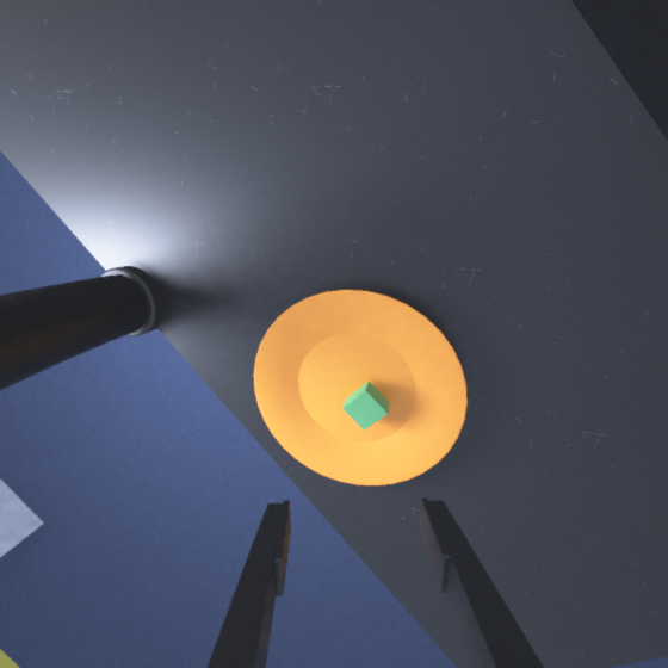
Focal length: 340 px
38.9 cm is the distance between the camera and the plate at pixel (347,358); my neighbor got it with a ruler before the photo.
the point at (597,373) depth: 33.1 cm
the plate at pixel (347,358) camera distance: 38.9 cm
